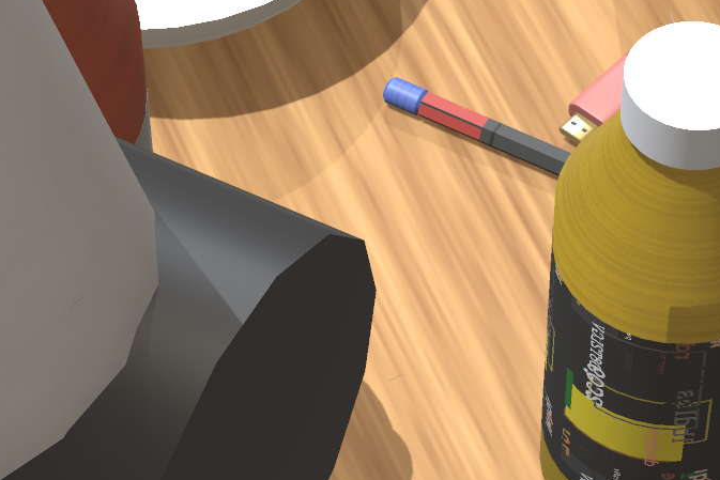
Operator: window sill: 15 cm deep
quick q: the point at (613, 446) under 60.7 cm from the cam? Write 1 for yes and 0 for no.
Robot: 0
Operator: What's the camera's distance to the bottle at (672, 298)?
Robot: 70.4 cm
